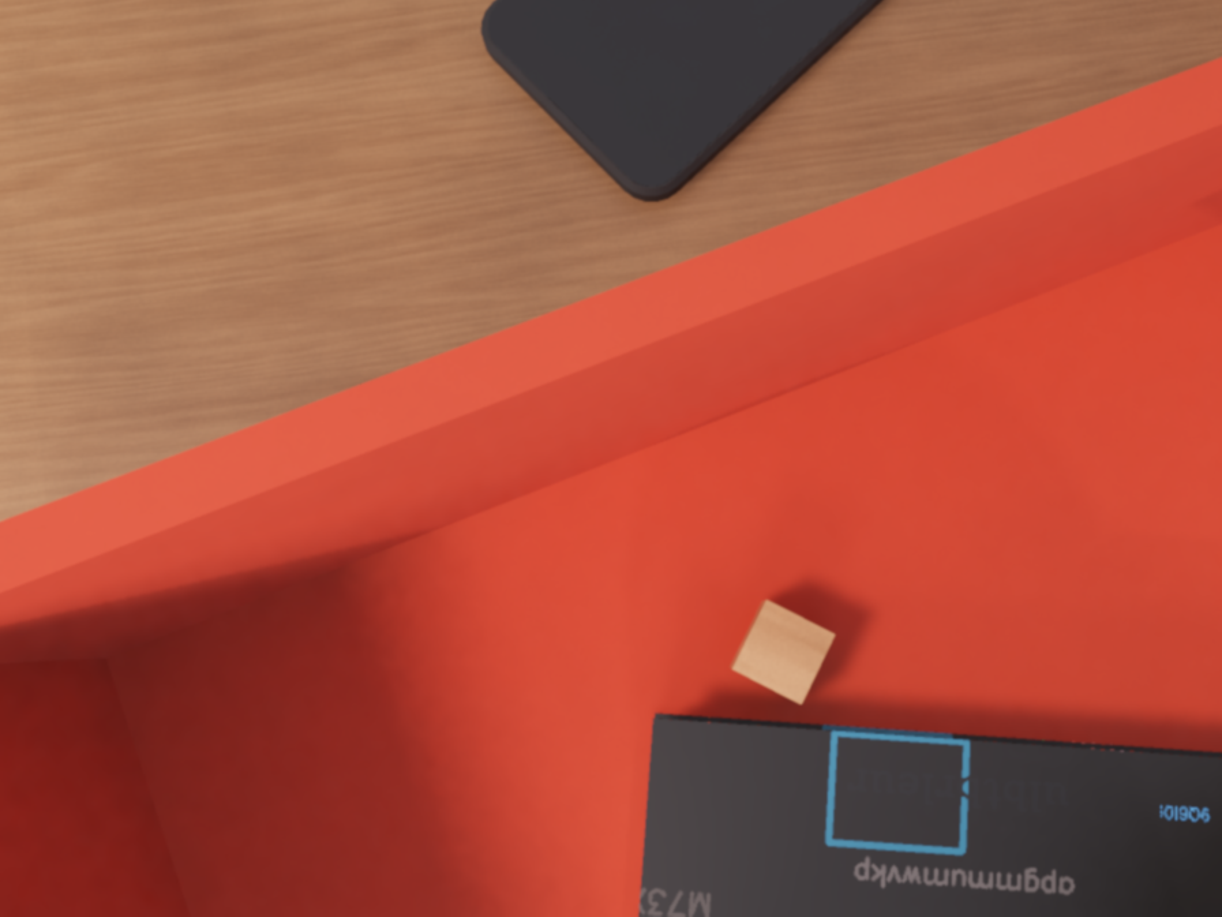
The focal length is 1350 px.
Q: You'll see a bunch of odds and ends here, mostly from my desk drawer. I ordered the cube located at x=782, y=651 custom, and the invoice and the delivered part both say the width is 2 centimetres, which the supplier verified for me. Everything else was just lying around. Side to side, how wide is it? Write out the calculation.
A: Real size ≈ 2.0 cm, as given
There's nothing to calculate: the width is 2.0 cm.
